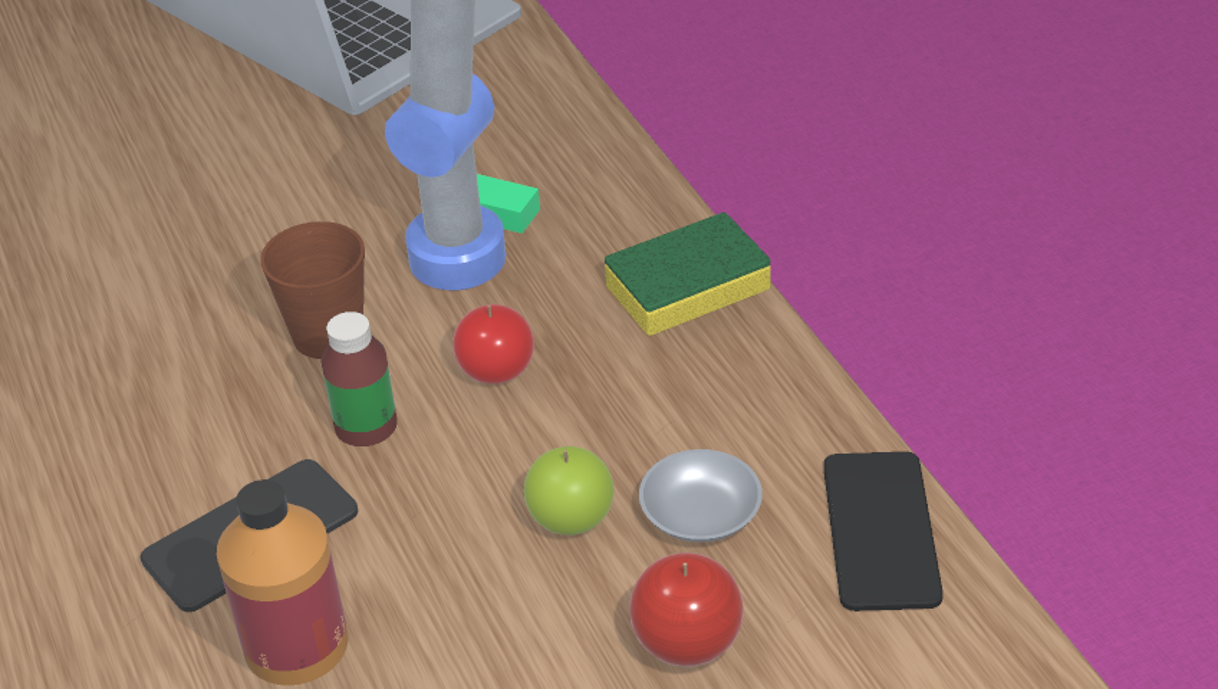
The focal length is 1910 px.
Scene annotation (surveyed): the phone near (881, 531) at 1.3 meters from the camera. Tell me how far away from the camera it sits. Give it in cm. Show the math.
Depth = 130.0 cm (your figure)
So the depth is 130.0 cm.
